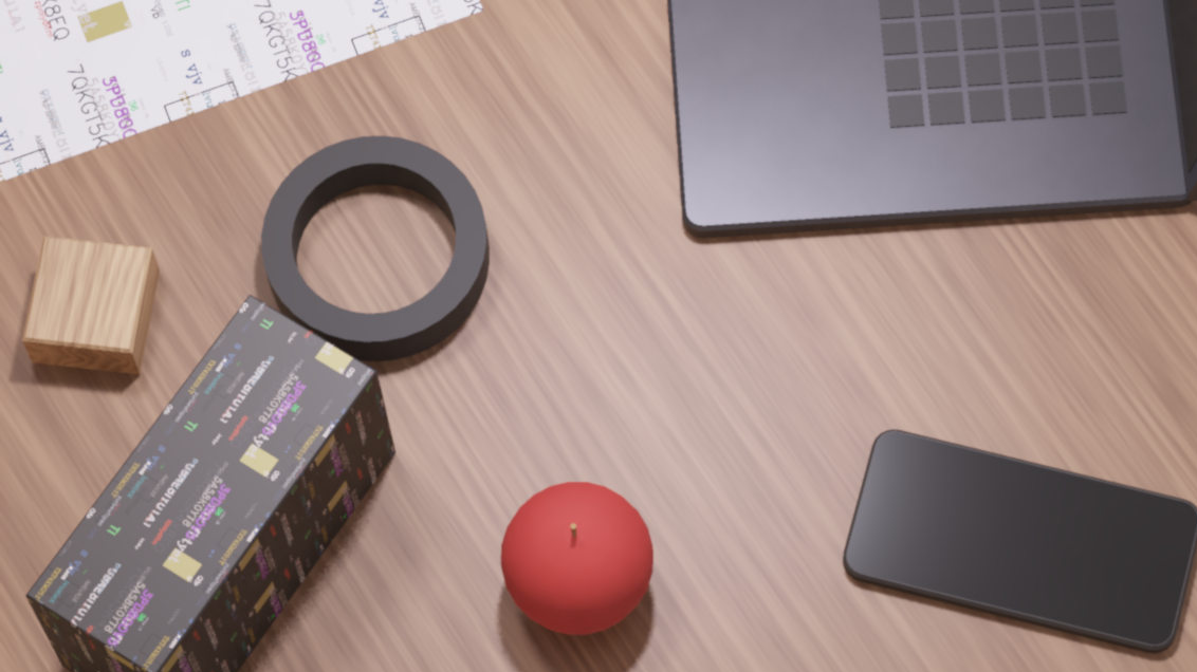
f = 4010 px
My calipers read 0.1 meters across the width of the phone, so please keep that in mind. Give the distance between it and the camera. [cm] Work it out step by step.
True size = 10.0 cm (as stated)
Endpoints: (1004, 616), (1041, 465)
Size in pixels = sqrt((1041 - 1004)^2 + (616 - 465)^2) = 155 px
Depth = focal length * true size / size in pixels = 4010 * 10.0 / 155 = 258.7 cm
